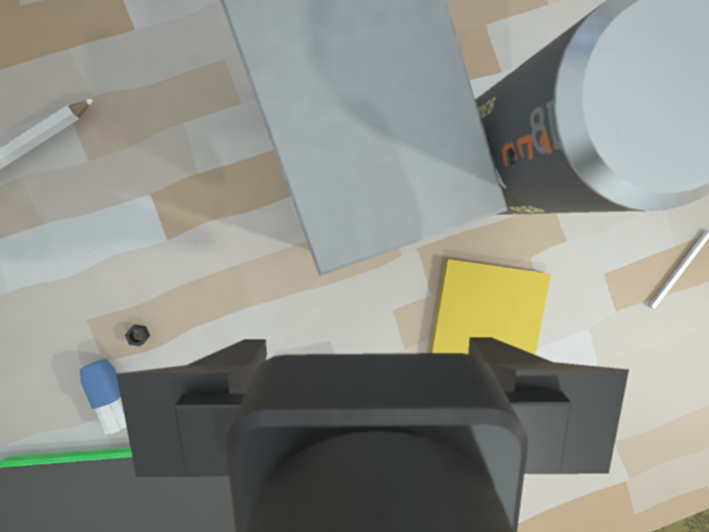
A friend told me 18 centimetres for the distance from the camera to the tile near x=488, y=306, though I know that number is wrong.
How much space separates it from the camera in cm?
23.6
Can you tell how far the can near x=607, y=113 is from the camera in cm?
9.9
